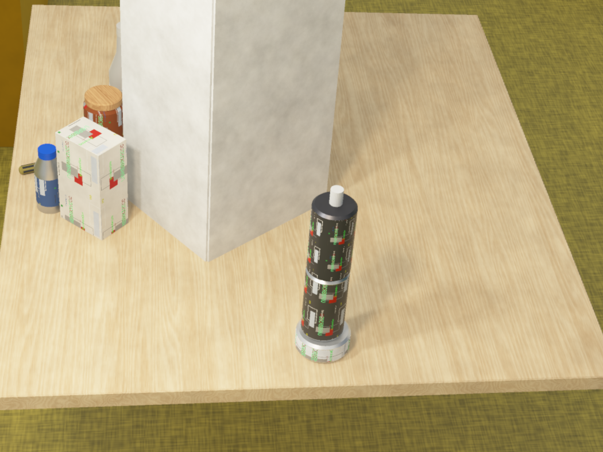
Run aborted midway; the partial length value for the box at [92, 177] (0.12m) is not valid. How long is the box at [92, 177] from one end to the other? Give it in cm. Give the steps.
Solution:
Distance ~ 210.7 cm
Edges: (89, 120), (95, 236)
Span in pixels = sqrt((95 - 89)**2 + (236 - 120)**2) = 116 px
Focal length ~ 1280 px
True span = distance * span in pixels / focal length = 210.7 * 116 / 1280 = 19.1 cm
